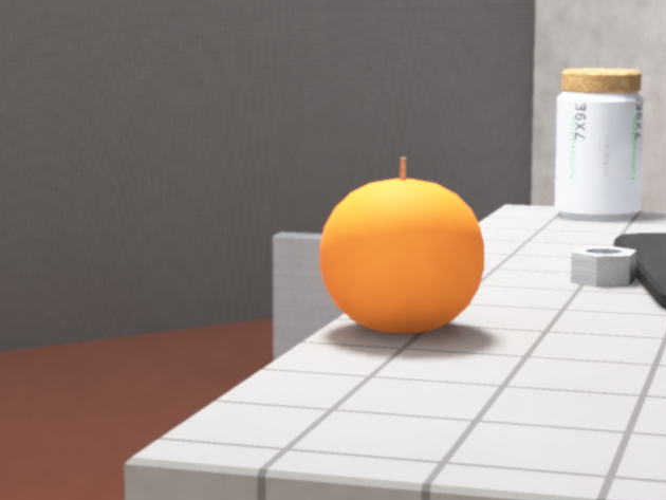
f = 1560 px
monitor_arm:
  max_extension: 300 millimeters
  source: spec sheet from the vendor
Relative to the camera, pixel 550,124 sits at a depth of 4962 millimeters.
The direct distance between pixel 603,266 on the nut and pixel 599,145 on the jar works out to 259 millimeters.
